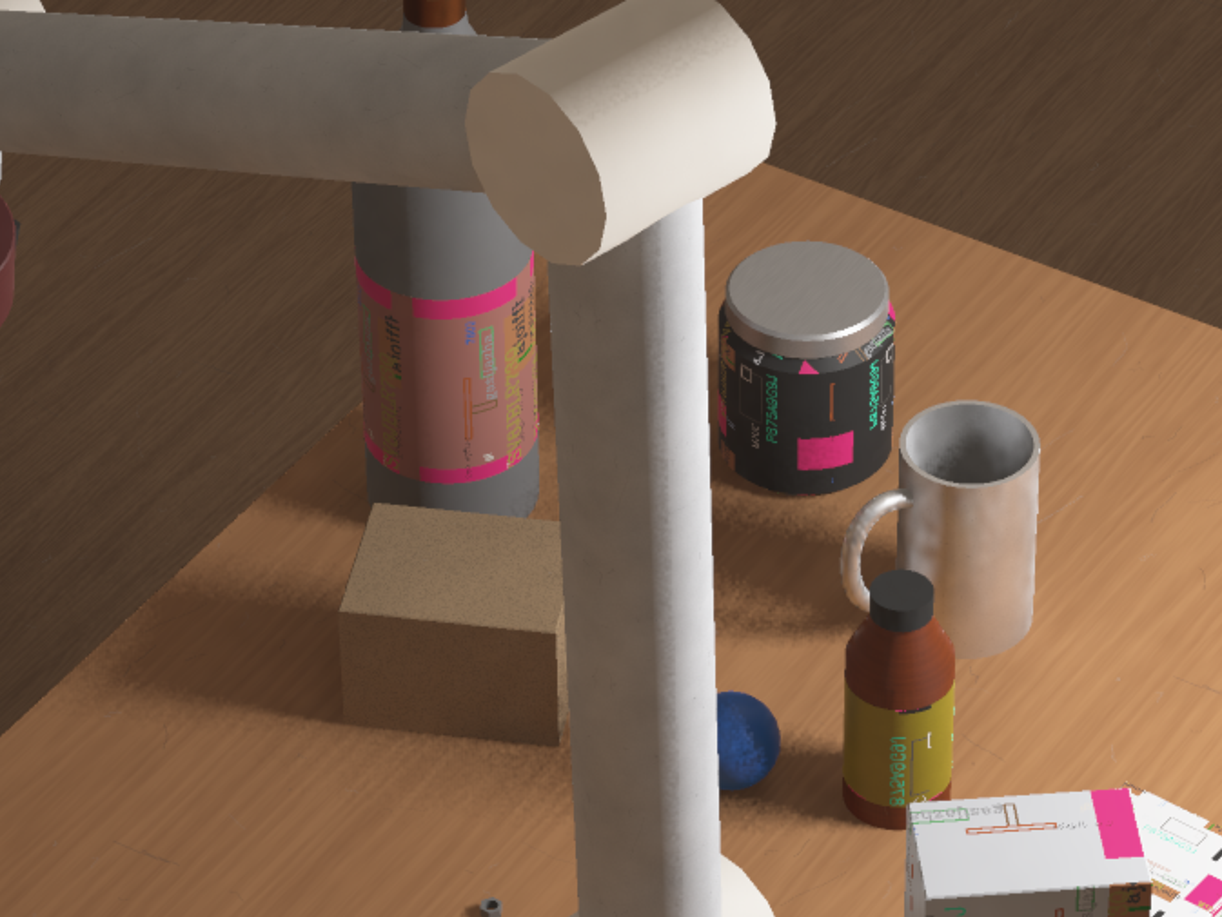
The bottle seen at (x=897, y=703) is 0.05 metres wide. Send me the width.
It's 0.05 metres, as stated.

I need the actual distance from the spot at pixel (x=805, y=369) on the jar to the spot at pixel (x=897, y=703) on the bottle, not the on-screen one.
Straight line: 0.25 metres.

